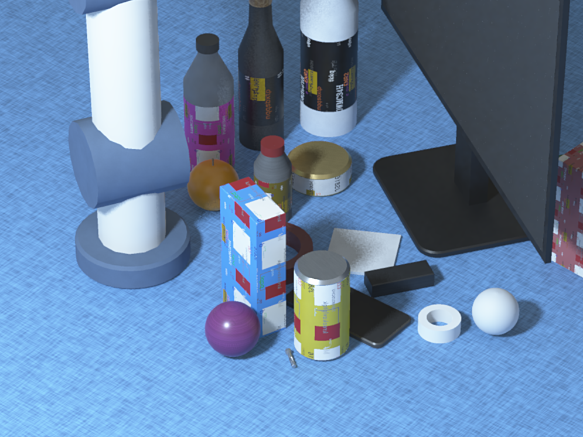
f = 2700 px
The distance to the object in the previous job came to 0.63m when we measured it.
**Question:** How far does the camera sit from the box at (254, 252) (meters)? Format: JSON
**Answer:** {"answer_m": 3.18}

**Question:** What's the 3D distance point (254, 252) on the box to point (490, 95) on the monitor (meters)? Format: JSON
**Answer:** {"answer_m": 0.35}

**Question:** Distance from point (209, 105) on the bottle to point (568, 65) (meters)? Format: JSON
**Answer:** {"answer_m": 0.58}

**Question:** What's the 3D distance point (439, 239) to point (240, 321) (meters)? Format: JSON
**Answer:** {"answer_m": 0.34}

